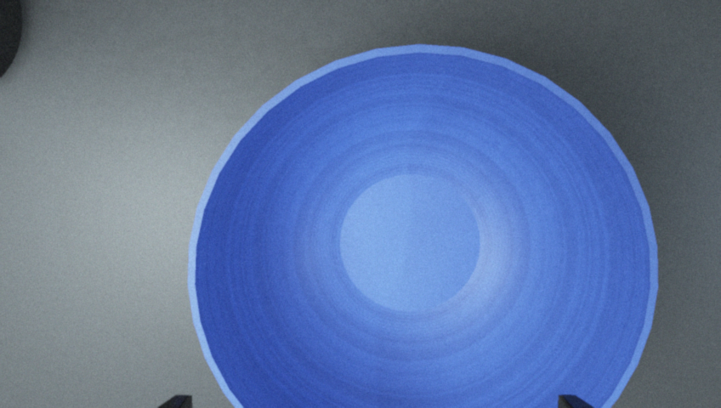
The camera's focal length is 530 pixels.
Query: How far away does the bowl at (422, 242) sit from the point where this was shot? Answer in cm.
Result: About 29.6 centimeters
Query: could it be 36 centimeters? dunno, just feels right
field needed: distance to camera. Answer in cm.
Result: About 29.6 centimeters
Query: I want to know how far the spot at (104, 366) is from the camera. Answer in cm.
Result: About 32.1 centimeters
